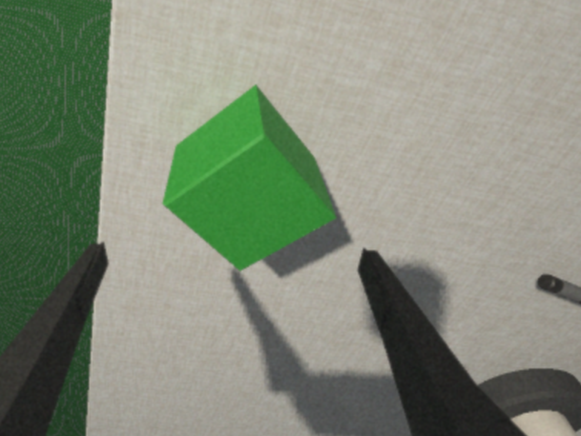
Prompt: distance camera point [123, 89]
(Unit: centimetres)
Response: 15.3 cm.

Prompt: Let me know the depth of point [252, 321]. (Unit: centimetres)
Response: 26.8 cm.

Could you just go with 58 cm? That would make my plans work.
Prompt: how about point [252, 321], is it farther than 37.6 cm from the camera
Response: No.

